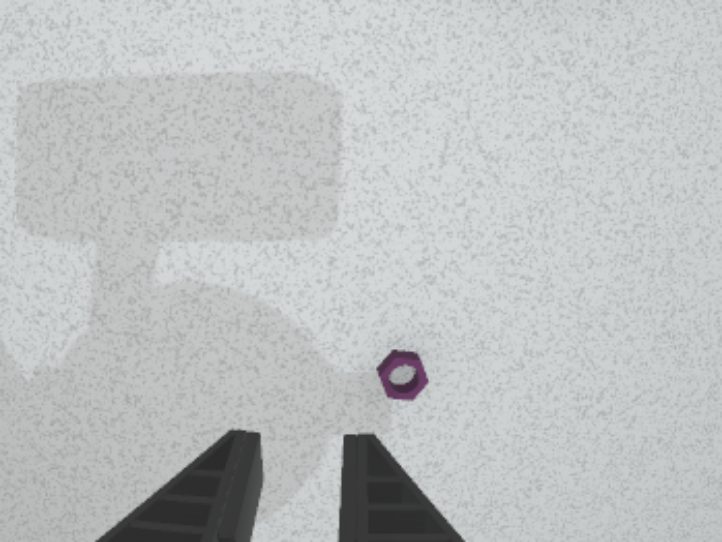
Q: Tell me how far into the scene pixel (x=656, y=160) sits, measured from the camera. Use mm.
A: Roughly 187 mm.
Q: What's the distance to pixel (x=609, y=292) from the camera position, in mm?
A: 196 mm, roughly.
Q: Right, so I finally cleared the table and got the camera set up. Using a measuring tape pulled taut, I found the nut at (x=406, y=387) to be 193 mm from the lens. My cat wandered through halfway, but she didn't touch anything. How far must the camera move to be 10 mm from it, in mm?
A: That comes to 183 mm.
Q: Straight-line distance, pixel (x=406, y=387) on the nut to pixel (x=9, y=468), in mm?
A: 134 mm
